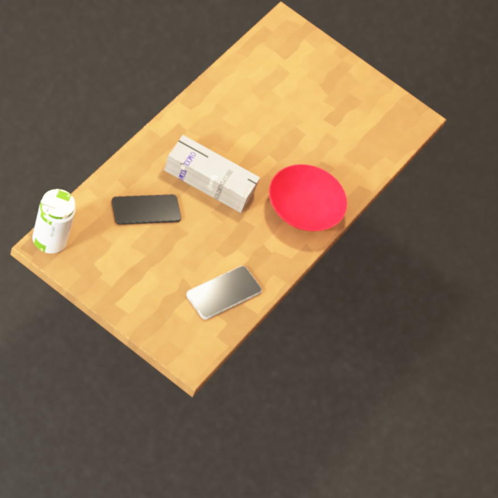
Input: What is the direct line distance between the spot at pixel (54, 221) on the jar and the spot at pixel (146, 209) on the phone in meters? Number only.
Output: 0.28
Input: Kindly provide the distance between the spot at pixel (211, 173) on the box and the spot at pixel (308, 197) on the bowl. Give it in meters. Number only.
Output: 0.24
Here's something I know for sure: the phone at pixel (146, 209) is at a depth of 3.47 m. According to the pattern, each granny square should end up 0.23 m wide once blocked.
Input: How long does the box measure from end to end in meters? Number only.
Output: 0.19
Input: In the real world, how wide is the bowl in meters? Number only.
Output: 0.16
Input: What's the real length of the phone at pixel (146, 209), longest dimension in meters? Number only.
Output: 0.14
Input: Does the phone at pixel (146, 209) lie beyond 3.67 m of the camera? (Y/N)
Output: N
